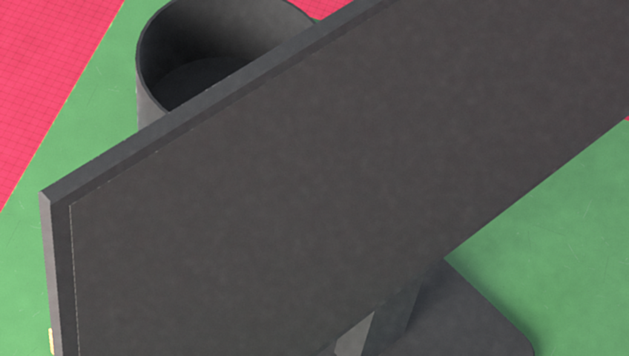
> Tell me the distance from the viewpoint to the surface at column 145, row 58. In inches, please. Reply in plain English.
45.3 in or so.
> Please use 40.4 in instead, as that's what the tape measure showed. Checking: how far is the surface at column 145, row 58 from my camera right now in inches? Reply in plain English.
40.4 in from the camera.
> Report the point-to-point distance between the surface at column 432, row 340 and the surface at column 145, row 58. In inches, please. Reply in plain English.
12.3 in
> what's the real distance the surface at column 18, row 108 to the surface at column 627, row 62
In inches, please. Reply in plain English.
49.7 in
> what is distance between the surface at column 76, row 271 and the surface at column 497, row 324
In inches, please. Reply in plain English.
It comes to 20.9 in.
